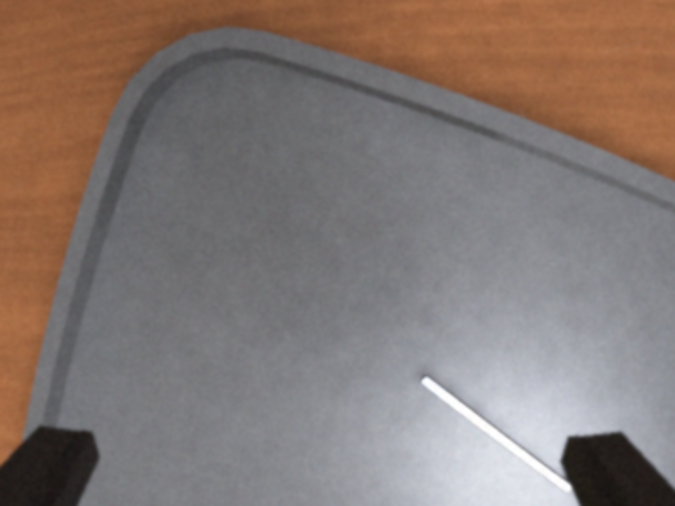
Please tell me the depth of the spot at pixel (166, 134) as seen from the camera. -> Around 18.4 cm
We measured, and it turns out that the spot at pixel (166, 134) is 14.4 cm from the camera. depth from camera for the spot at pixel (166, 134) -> 14.4 cm
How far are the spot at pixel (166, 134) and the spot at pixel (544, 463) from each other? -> Around 13.2 cm
